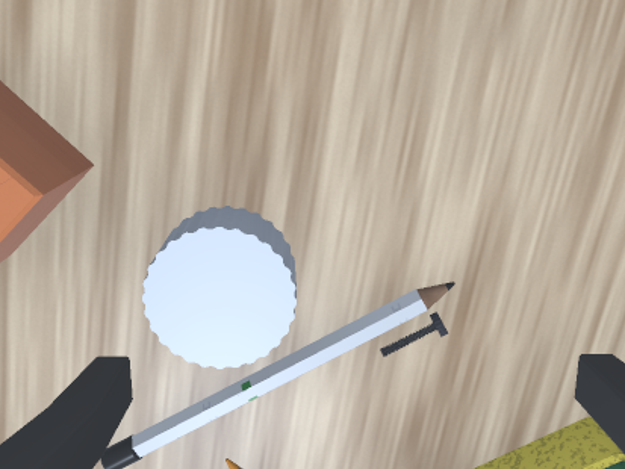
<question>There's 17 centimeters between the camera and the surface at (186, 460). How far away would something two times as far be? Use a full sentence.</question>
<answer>Going by the figure you gave, it's 34 centimeters.</answer>
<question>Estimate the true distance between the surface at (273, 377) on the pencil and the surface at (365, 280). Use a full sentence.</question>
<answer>Taking depth into account, the surface at (273, 377) on the pencil and the surface at (365, 280) are 3.6 centimeters apart.</answer>
